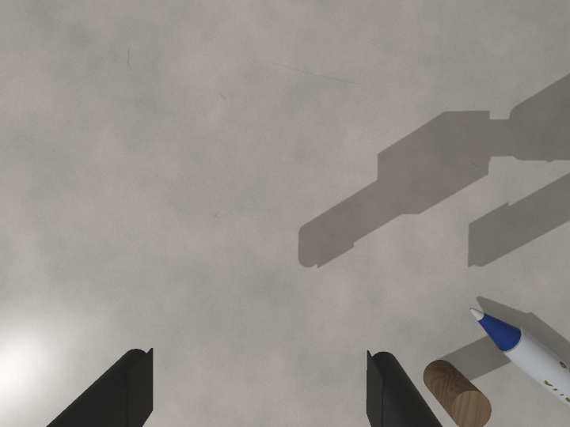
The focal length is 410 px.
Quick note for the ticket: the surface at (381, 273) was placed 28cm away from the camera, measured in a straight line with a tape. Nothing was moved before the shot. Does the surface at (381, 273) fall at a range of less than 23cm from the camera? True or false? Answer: false
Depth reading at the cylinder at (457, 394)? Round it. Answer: about 24cm
